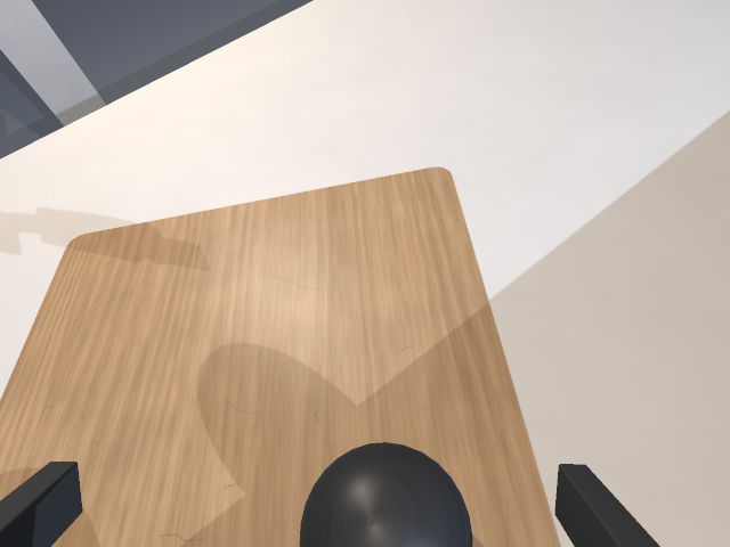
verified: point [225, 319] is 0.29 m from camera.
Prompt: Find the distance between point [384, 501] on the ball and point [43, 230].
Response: 0.38 m.

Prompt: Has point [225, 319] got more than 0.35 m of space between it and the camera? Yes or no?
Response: No.

